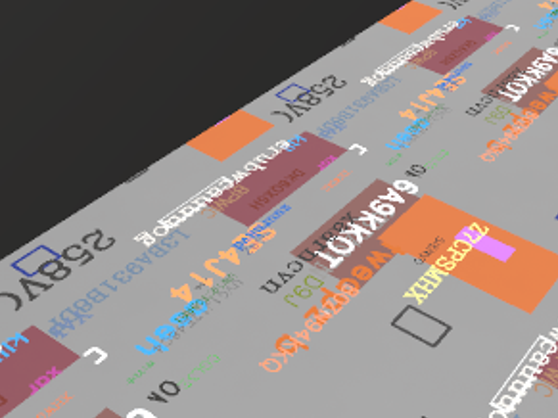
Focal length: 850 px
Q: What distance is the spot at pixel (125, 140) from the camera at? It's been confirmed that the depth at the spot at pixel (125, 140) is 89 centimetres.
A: 89 centimetres
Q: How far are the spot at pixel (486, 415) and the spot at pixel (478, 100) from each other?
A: 21.8 centimetres
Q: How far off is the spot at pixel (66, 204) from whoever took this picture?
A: 86.2 centimetres
